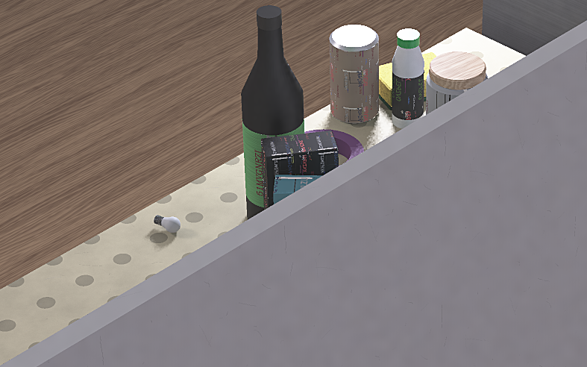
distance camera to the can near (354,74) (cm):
271
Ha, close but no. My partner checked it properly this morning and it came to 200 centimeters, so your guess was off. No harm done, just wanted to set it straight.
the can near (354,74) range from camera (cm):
200
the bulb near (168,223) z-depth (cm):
189
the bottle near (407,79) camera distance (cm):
199
